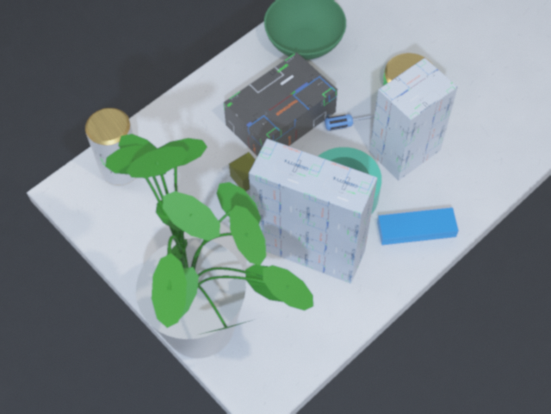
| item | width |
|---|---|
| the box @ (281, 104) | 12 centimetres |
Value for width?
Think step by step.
Real size = 12.0 cm, as given
Answer: 12.0 cm
